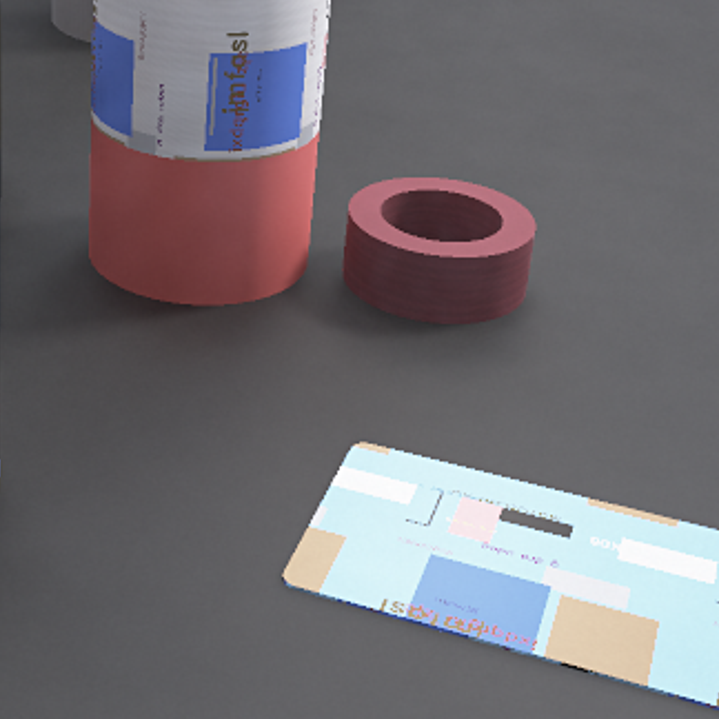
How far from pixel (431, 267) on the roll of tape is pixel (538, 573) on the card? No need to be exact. 0.1 m
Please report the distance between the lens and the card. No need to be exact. Roughly 0.31 m.
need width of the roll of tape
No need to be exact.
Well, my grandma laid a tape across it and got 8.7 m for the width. It looks closer to 0.05 m, so I'd double-check that 8.7 m.
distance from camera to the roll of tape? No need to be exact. 0.4 m or so.
